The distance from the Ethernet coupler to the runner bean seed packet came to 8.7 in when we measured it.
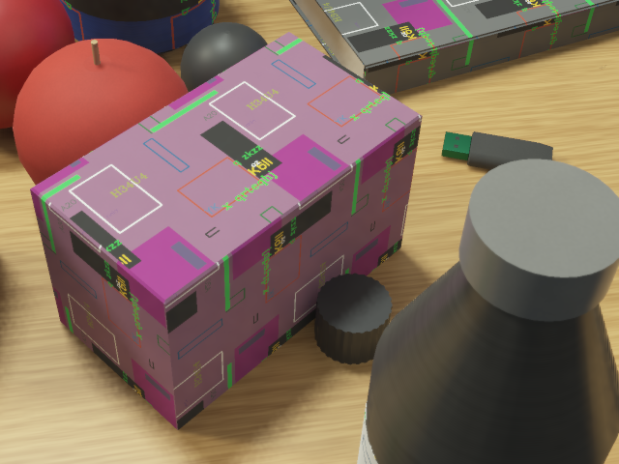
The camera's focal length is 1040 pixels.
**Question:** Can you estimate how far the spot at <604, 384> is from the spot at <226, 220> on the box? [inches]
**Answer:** 6 in.

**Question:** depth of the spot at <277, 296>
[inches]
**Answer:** 14.5 in.

